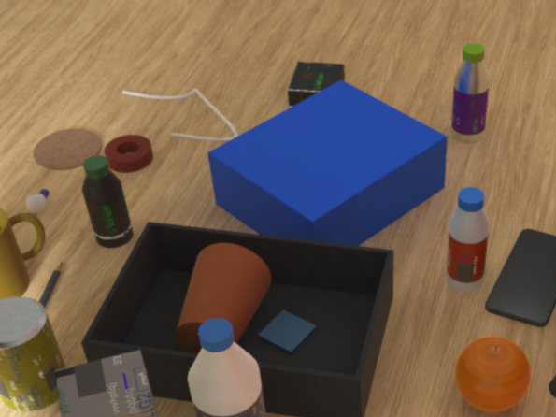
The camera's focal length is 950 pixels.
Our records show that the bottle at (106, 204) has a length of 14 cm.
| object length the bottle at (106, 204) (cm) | 14 |
